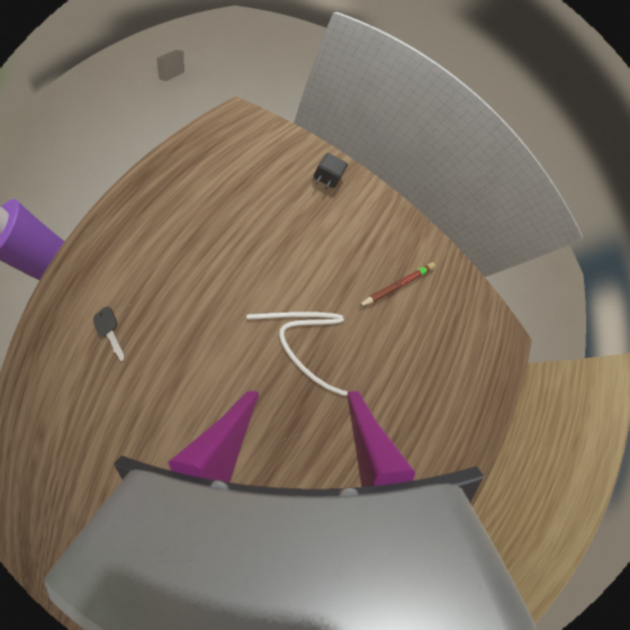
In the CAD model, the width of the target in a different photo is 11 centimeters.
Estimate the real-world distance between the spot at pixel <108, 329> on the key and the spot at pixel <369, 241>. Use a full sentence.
A string stretched from the spot at pixel <108, 329> on the key to the spot at pixel <369, 241> would measure 30.5 centimeters.
